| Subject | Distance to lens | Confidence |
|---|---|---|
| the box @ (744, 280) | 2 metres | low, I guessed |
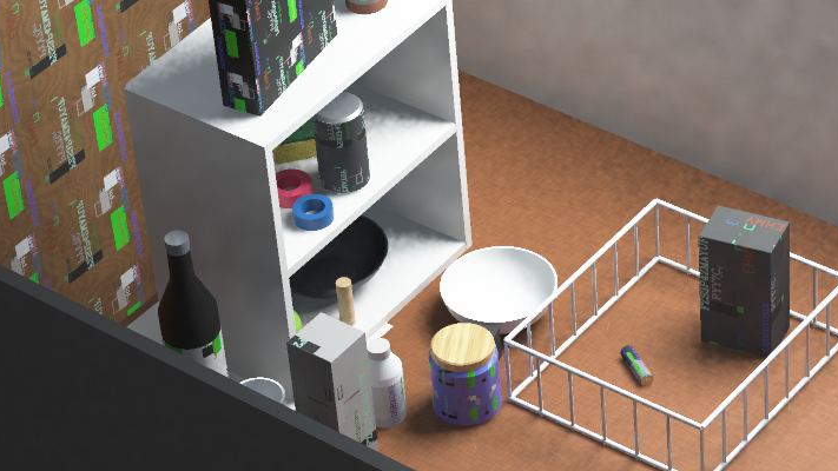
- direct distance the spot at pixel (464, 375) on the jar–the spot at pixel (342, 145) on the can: 0.3 metres
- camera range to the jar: 4.2 metres
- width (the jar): 0.1 metres
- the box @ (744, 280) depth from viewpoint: 4.3 metres
